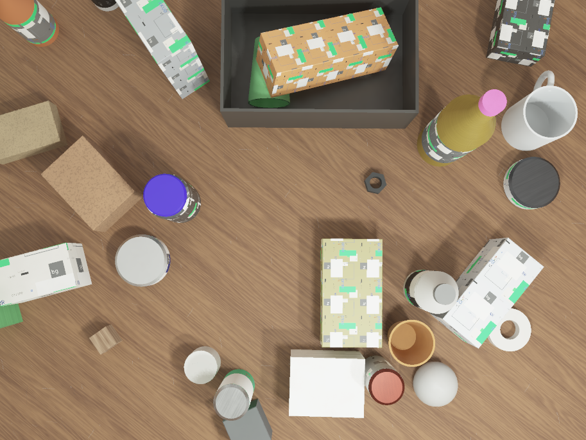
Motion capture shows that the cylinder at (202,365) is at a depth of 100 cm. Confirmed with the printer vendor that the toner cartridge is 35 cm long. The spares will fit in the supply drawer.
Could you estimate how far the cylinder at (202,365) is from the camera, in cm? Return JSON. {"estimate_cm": 100}
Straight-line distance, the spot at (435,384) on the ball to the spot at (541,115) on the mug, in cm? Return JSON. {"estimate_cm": 47.4}
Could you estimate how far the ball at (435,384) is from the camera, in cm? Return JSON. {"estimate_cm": 97.9}
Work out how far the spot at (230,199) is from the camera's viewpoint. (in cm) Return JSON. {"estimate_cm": 106.4}
